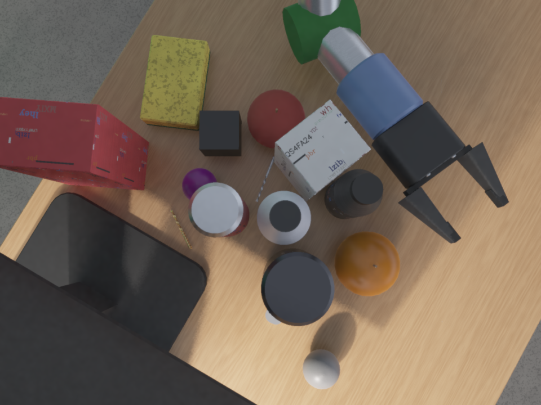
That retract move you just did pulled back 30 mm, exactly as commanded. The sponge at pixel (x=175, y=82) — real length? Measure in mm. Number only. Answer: 110
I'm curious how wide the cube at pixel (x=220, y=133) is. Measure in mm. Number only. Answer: 49
